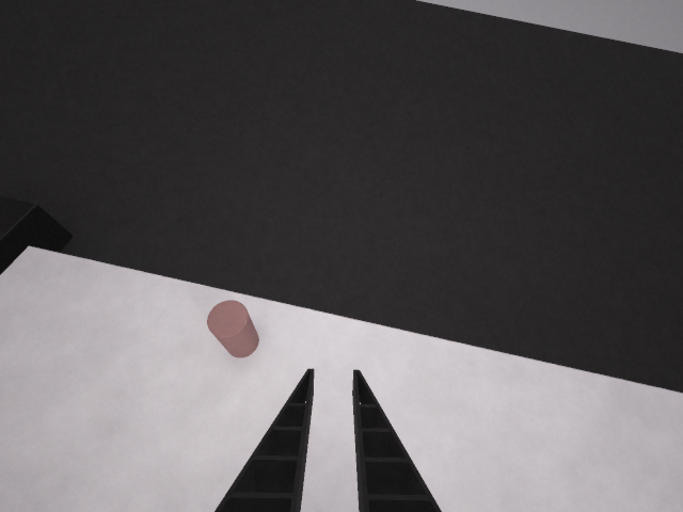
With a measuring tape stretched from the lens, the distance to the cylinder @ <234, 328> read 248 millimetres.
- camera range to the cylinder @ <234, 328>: 248 millimetres
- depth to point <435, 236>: 1332 millimetres
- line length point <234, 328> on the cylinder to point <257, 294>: 881 millimetres
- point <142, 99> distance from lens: 1652 millimetres
